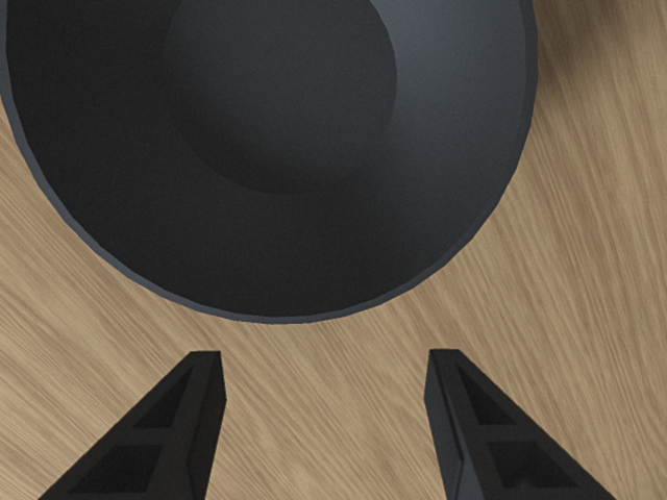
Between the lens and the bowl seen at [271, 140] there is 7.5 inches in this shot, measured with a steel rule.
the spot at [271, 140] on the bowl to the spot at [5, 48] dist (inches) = 3.3
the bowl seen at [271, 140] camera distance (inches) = 7.5
